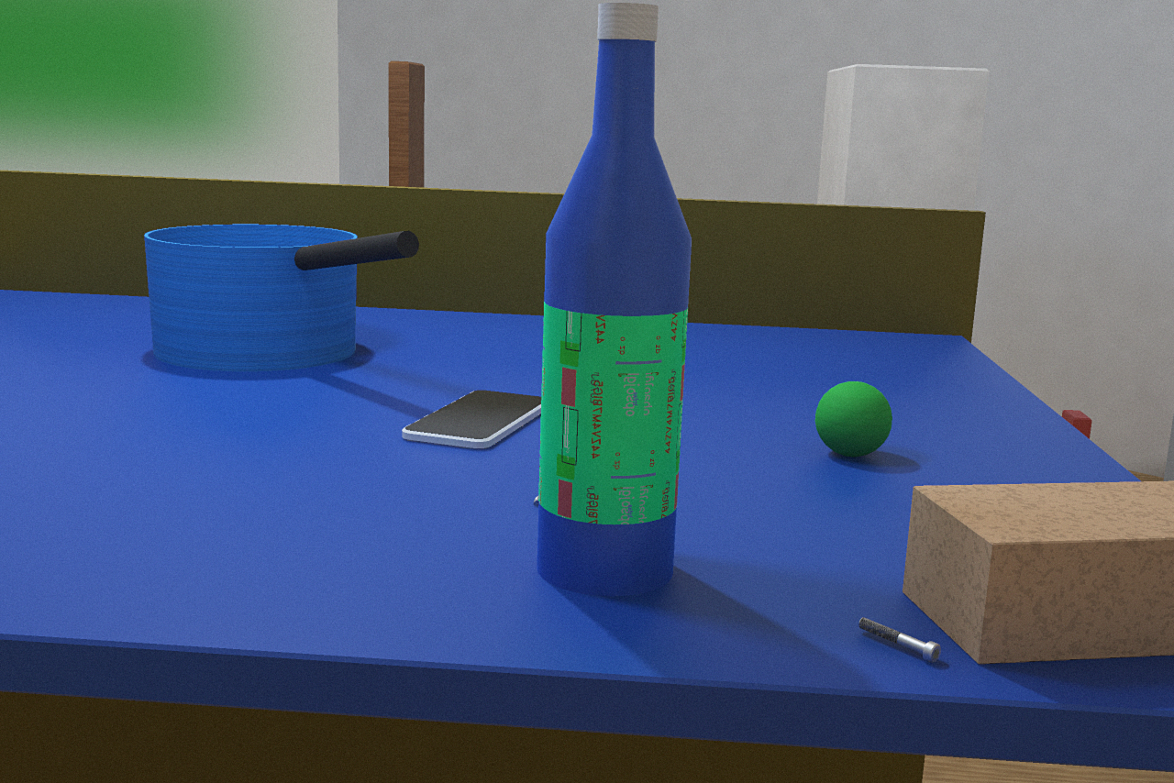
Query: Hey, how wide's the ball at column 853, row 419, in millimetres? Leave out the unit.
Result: 55
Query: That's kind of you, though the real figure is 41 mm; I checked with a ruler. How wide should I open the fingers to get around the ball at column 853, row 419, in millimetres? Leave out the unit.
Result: 41
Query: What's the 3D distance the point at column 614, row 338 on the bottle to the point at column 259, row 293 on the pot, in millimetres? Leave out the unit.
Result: 439
